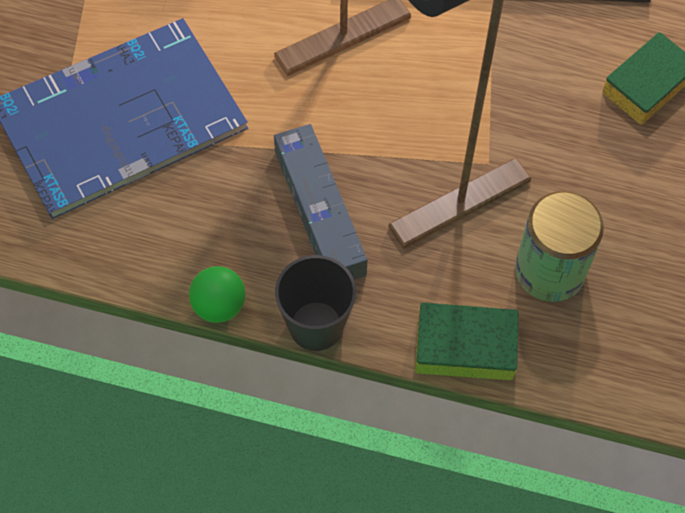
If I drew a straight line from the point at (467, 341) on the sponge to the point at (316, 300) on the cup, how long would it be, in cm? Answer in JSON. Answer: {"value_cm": 16}
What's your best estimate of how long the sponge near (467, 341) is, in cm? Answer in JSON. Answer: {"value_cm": 10}
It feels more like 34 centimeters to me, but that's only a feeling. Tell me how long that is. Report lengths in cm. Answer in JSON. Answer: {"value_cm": 10}
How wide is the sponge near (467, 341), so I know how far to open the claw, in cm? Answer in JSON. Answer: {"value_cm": 7}
